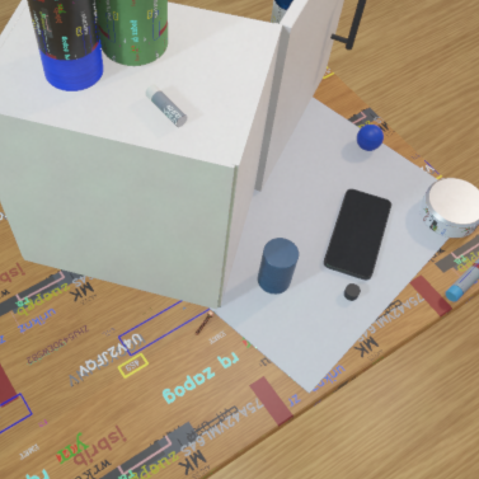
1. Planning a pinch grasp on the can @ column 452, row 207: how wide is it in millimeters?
My estimate is 84mm.
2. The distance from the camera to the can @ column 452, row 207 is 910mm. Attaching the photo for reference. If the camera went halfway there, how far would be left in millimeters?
That comes to 455mm.
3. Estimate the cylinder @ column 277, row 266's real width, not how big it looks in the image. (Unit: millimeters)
43mm wide.
